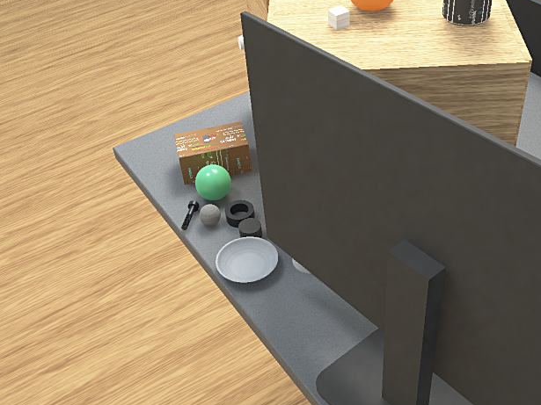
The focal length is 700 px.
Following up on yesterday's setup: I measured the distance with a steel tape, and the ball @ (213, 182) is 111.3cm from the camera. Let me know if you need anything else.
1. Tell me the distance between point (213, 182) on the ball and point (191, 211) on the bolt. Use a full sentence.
Between point (213, 182) on the ball and point (191, 211) on the bolt, the distance is 5.9cm.
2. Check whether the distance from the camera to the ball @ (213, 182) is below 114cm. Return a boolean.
True
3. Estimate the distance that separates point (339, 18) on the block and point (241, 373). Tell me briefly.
Straight-line distance, point (339, 18) on the block to point (241, 373): 125.6cm.
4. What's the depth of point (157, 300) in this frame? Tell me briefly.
The camera is separated from point (157, 300) by 216.3cm.
